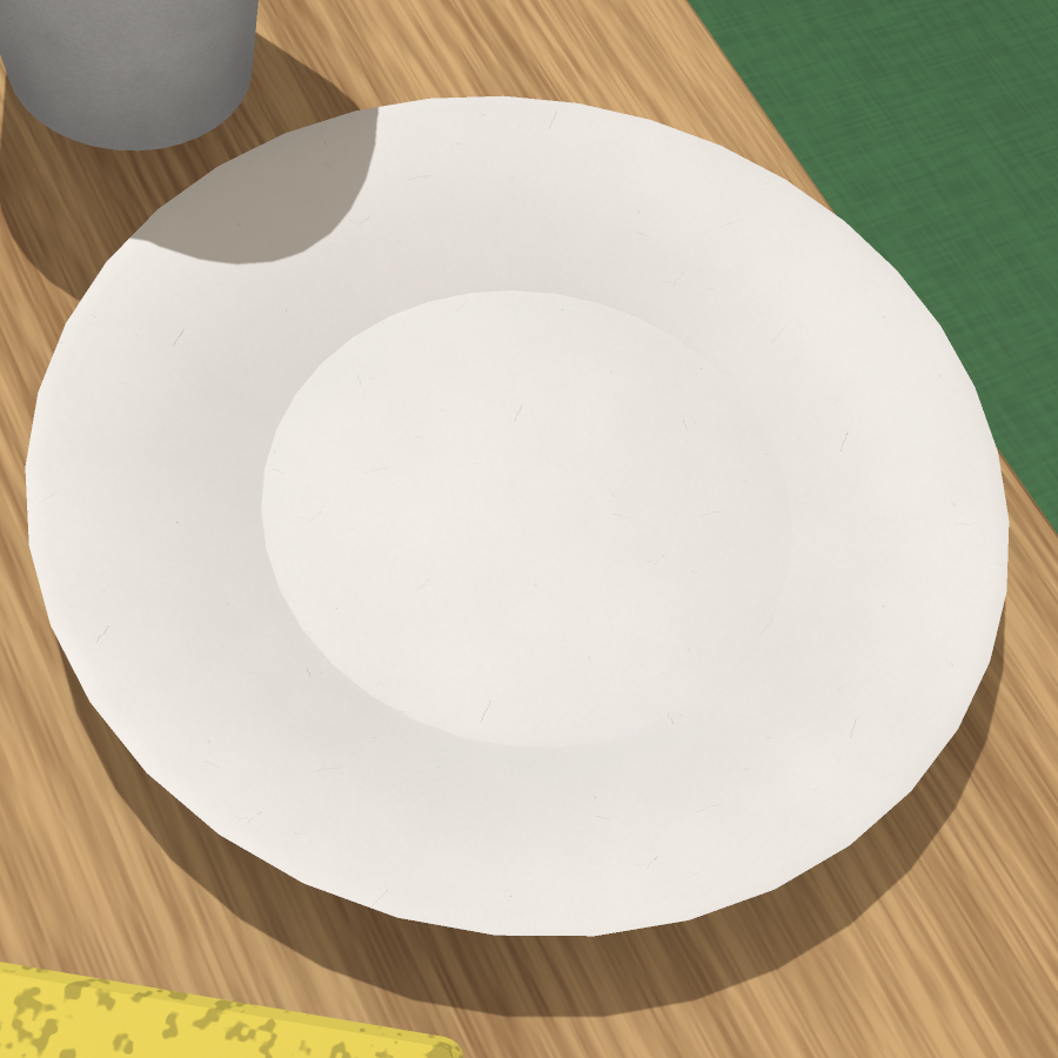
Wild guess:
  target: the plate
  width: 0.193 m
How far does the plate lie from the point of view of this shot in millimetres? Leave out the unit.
321
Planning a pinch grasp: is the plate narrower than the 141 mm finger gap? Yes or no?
No
